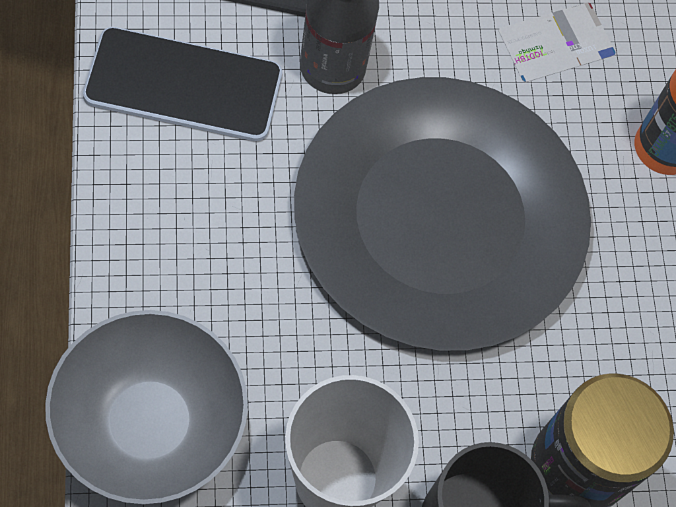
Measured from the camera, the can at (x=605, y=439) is 35.4 in away.
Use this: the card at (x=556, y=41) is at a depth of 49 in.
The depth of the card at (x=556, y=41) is 49 in.
